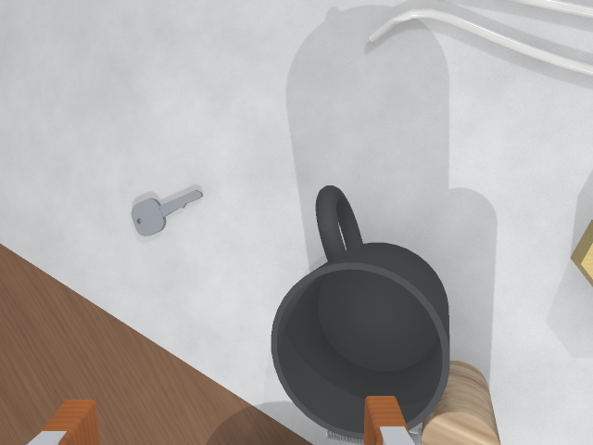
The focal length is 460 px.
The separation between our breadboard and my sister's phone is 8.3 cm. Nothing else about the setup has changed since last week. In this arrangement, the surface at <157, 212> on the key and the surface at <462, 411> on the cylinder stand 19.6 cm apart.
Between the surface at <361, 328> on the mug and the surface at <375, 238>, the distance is 4.8 cm.
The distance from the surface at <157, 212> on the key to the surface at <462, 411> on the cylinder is 19.6 cm.
